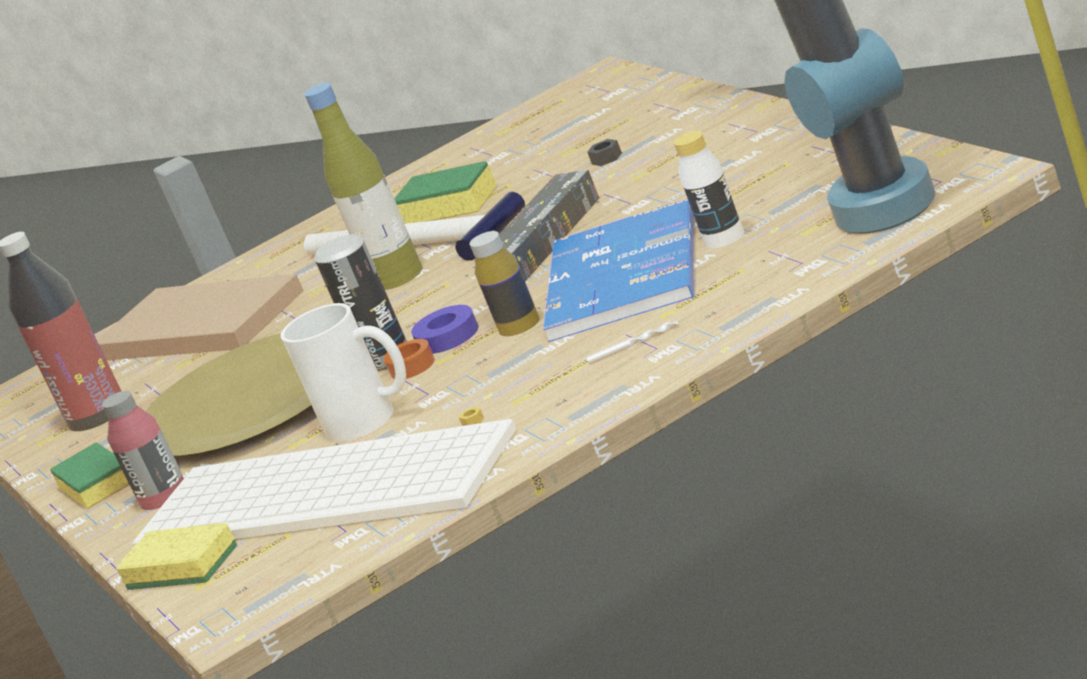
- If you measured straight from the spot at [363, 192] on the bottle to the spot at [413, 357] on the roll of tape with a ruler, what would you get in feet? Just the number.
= 1
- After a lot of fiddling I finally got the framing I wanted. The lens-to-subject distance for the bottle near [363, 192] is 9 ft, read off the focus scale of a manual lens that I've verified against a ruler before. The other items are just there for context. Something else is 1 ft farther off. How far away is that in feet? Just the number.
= 10
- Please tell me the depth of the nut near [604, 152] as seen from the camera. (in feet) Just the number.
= 9
